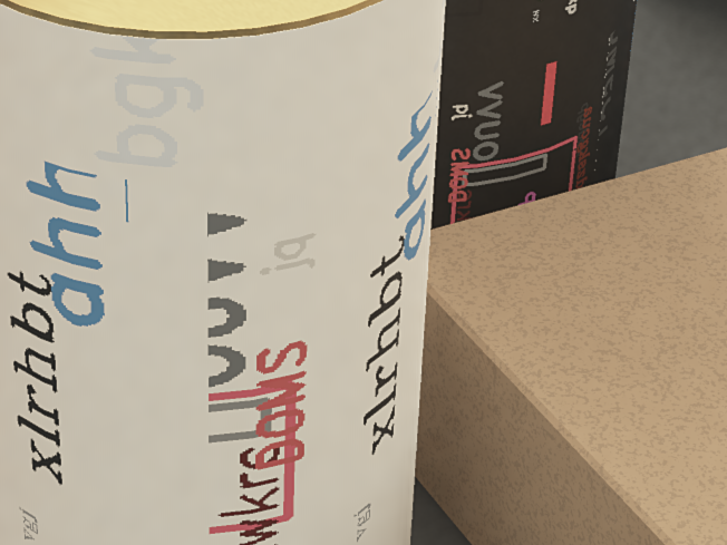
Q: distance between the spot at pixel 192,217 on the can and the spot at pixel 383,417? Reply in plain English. 2 inches or so.
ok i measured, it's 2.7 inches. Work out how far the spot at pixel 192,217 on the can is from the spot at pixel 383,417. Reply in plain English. Using the given value, 2.7 inches.
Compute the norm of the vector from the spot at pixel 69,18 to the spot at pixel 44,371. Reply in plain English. Straight line: 2.9 inches.
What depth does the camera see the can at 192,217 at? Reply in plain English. It's 13.7 inches away.
